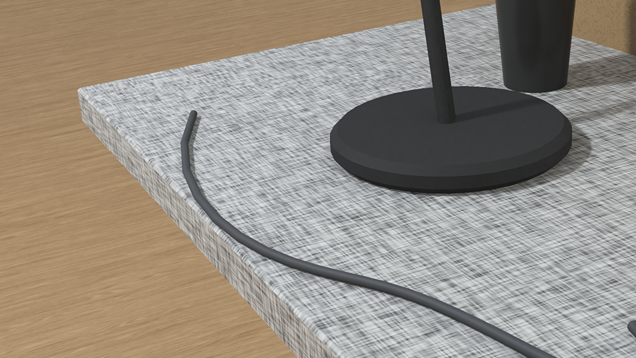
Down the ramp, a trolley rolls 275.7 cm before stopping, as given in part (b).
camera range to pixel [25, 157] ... 279.8 cm
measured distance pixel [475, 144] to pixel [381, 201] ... 7.1 cm
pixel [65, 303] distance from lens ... 207.9 cm
